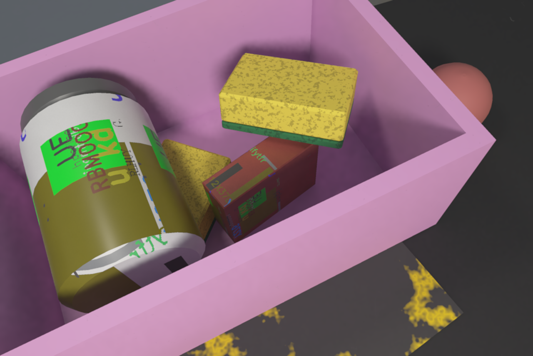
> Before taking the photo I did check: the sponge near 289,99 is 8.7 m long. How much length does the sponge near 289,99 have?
Roughly 8.7 centimetres. The 8.7 m figure must have the wrong number or unit.
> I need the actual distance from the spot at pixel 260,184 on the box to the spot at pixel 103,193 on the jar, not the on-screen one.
10.4 centimetres
